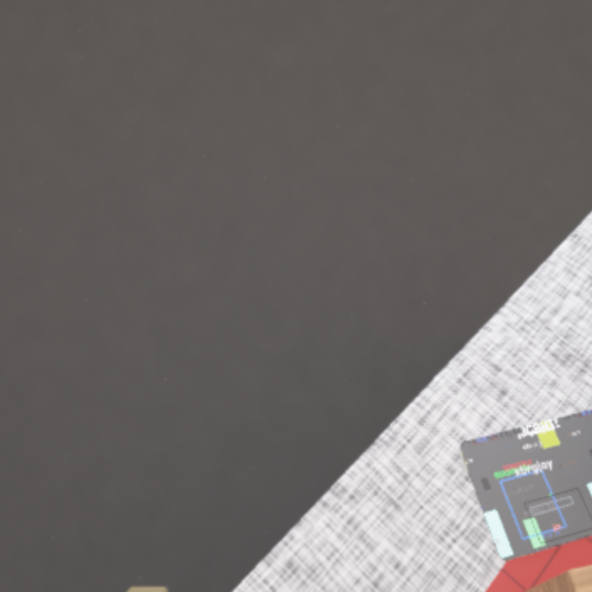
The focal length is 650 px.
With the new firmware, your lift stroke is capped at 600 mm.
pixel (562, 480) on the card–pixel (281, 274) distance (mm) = 955
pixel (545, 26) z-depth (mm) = 1657
